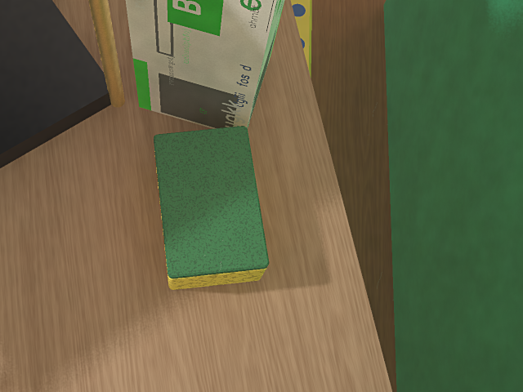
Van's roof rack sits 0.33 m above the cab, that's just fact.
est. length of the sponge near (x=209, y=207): 0.092 m
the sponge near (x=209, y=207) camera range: 0.357 m
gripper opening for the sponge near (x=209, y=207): 0.056 m
